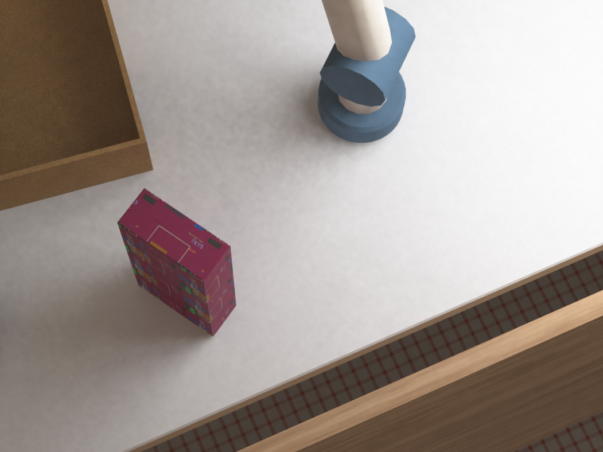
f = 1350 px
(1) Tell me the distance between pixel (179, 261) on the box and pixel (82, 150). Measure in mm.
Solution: 283 mm.
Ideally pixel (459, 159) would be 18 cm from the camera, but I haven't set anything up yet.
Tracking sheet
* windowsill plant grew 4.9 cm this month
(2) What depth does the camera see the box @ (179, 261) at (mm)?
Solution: 1136 mm.
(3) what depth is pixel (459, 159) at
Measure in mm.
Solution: 1377 mm.
